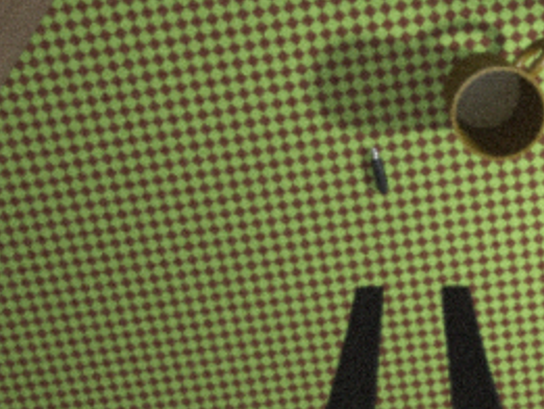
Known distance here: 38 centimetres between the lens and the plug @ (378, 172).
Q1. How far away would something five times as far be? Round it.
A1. 190 centimetres.

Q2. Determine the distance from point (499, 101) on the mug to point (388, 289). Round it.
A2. 17 centimetres.

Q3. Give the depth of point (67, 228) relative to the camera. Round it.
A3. 46 centimetres.

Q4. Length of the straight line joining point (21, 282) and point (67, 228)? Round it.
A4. 6 centimetres.

